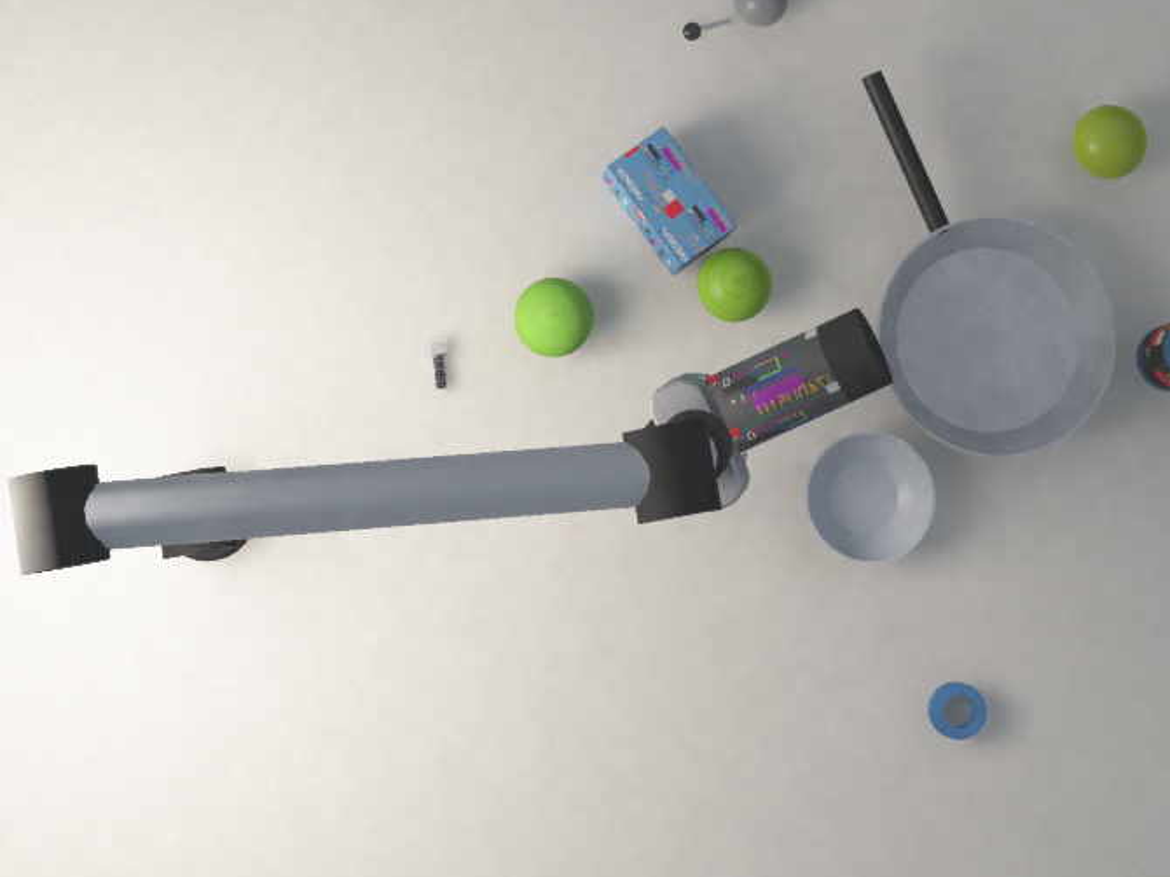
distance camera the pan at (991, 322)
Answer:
2.33 metres
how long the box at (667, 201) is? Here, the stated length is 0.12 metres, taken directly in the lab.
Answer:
0.12 metres
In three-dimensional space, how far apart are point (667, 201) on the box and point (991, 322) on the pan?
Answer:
0.36 metres
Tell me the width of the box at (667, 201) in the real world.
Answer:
0.08 metres
